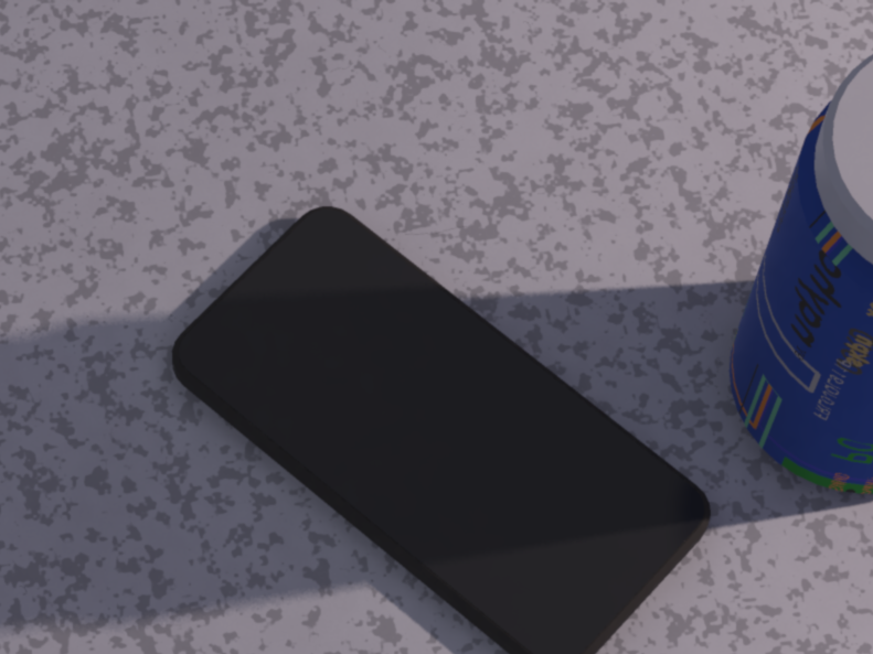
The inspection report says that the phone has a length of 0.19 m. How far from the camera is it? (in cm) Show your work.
True span ~ 19.0 cm (as stated)
Endpoints: (243, 273), (641, 601)
Span in the image = sqrt((641 - 243)**2 + (601 - 273)**2) = 516 px
Focal length ~ 2850 px
Depth = focal length * true span / span in the image = 2850 * 19.0 / 516 = 104.9 cm
